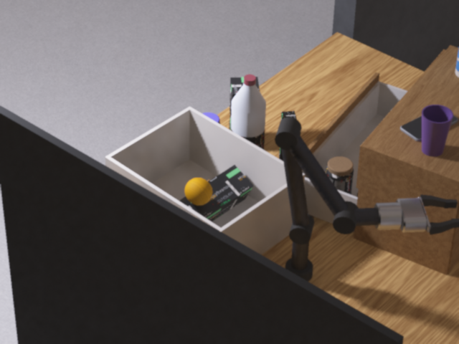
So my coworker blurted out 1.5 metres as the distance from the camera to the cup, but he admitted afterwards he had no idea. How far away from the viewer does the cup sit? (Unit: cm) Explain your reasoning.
Physical size ≈ 6.1 cm
Endpoints: (422, 130), (448, 130)
Size in the image = 448 - 422 = 26 px
Focal length ≈ 1390 px
Depth = focal length × physical size / size in the image = 1390 × 6.1 / 26 = 326.1 cm
